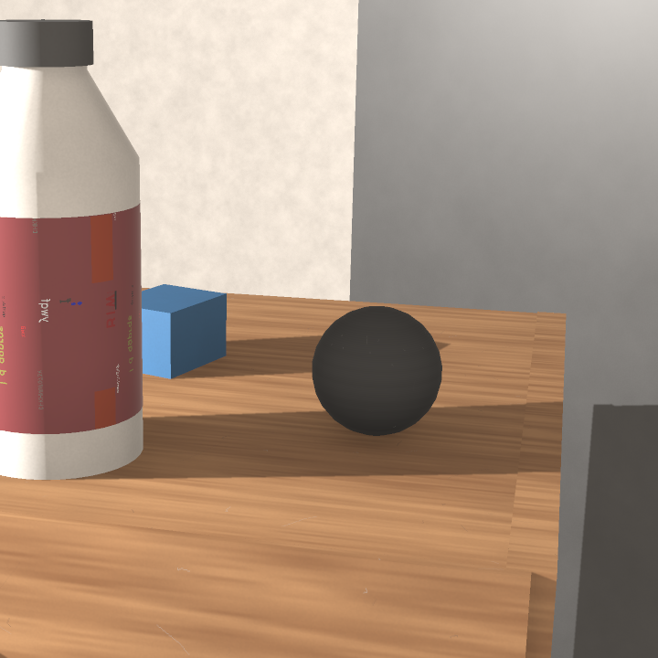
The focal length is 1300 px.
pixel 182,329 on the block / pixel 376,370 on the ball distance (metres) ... 0.111
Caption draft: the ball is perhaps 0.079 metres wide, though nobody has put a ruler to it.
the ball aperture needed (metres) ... 0.043
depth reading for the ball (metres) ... 0.42
